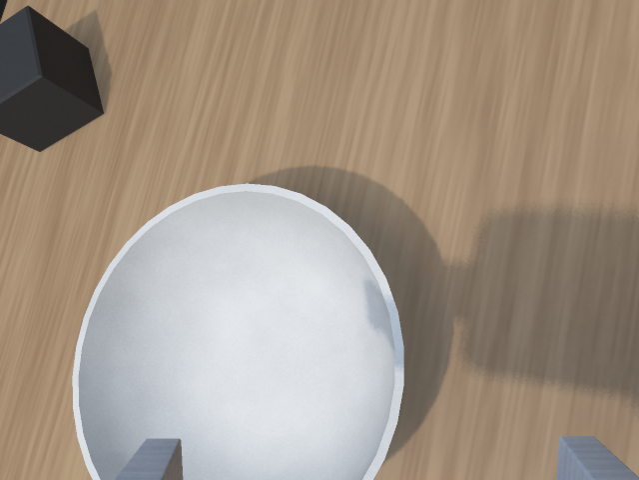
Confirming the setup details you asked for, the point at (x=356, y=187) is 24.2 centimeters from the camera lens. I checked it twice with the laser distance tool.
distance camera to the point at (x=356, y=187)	24.2 centimeters
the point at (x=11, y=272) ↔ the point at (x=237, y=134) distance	12.9 centimeters
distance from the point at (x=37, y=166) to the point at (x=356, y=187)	16.6 centimeters
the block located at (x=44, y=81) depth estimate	26.9 centimeters
